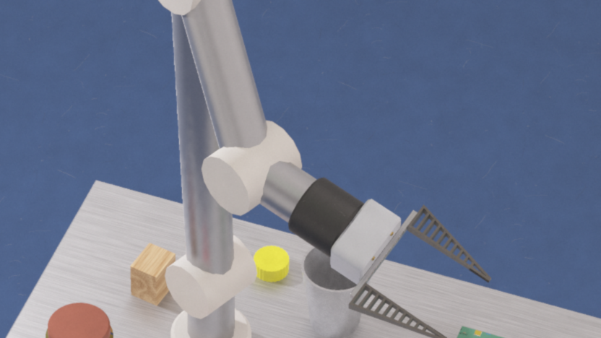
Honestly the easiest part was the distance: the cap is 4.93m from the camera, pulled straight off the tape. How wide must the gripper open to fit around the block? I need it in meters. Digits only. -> 0.06
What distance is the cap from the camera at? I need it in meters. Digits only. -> 4.93
